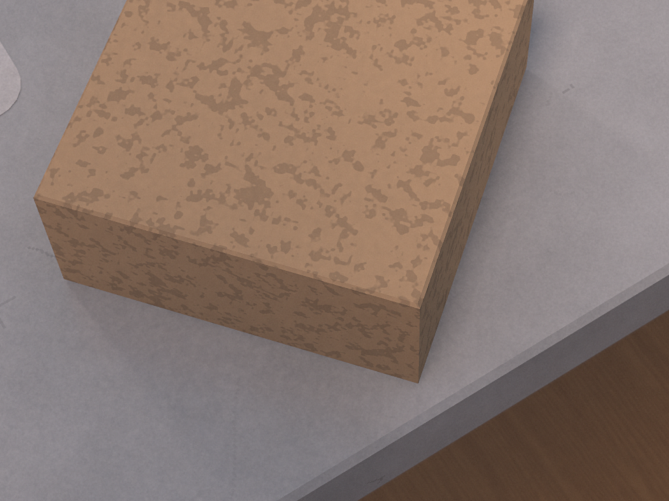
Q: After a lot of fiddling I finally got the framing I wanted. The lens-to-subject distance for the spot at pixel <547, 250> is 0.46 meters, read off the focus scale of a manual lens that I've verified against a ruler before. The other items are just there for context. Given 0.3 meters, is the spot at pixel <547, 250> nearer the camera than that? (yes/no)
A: no
